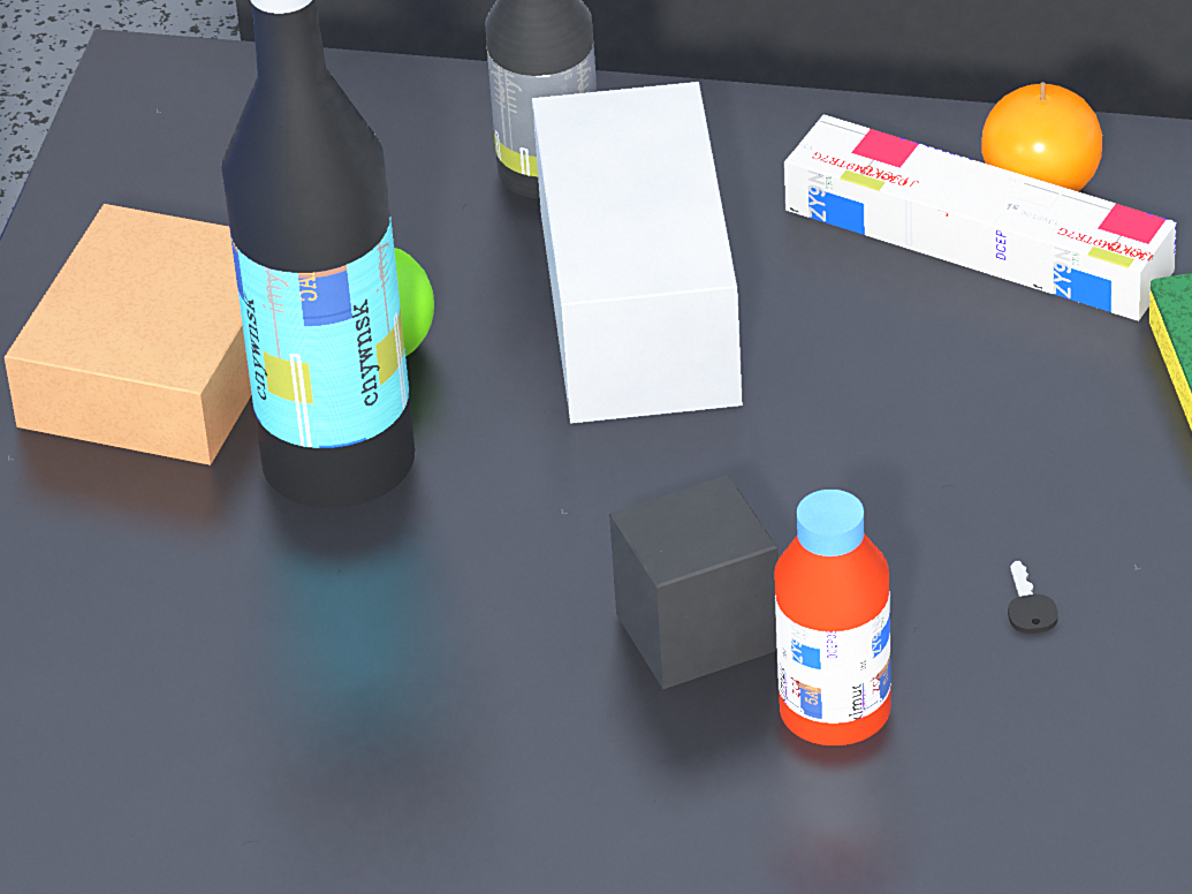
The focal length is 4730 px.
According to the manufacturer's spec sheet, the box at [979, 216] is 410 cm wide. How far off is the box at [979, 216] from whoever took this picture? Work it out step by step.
410 cm can't be right, so I'll go by the picture.
Real span: about 5.3 cm
Endpoints: (964, 265), (994, 167)
Span in the image = sqrt((994 - 964)^2 + (265 - 167)^2) = 102 px
Depth = focal length * real span / span in the image = 4730 * 5.3 / 102 = 245.8 cm
